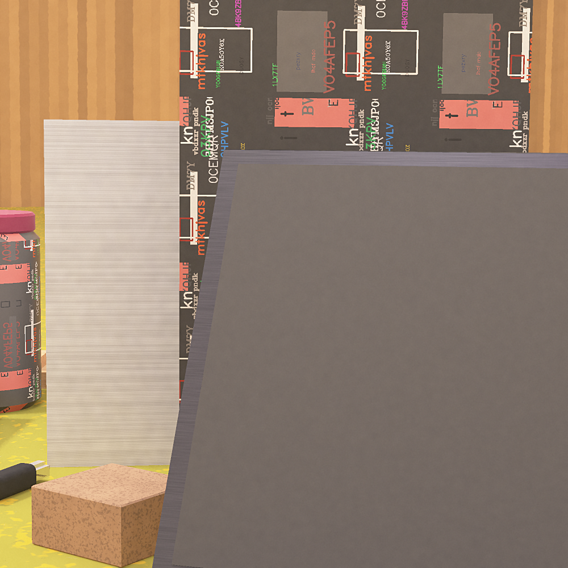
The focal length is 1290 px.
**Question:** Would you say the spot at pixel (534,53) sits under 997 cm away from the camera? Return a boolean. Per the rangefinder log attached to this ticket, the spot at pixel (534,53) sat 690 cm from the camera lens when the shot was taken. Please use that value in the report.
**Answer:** true

